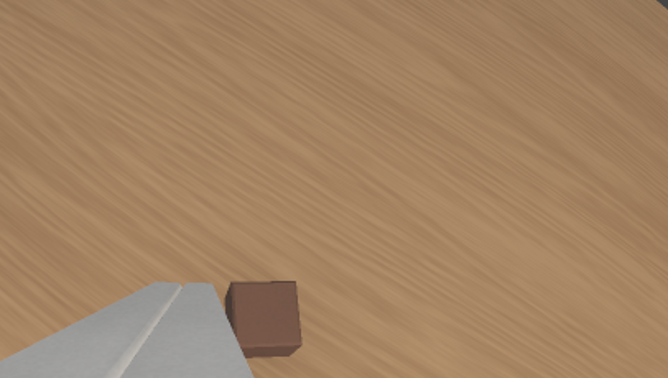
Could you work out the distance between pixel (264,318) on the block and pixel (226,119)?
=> 7.9 cm
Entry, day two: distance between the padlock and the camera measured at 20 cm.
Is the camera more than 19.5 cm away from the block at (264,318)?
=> no
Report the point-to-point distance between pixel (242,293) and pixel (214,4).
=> 12.8 cm
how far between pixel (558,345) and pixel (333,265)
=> 9.1 cm
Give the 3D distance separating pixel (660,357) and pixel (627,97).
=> 13.9 cm
